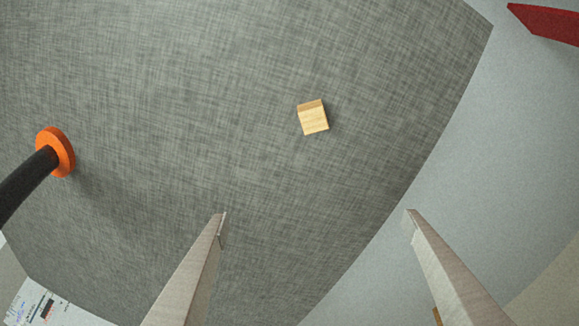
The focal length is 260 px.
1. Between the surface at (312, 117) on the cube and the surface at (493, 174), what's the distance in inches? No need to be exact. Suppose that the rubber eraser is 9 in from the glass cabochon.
72
